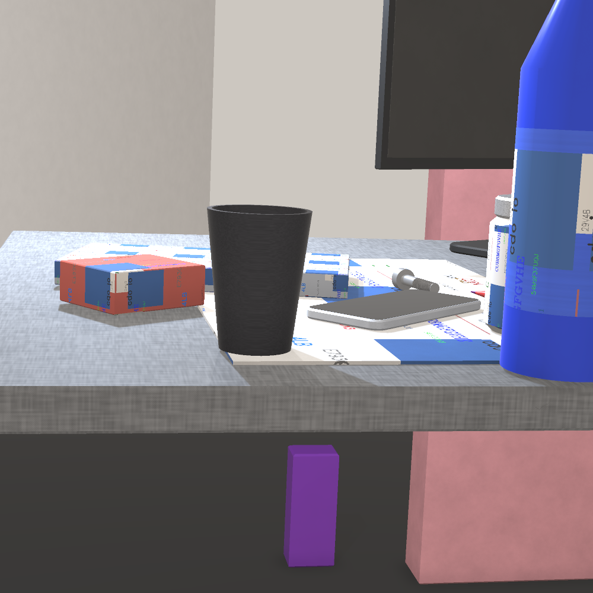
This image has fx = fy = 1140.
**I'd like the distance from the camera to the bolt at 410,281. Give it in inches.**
That's 39.2 inches.

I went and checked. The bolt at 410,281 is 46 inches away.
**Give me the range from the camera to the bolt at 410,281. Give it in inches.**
Based on your figure, 46 inches.

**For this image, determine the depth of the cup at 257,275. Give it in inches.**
The camera is 32.7 inches from the cup at 257,275.

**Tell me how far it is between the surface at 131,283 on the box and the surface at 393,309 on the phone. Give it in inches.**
9.1 inches

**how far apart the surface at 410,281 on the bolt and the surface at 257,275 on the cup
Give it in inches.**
It comes to 14.5 inches.

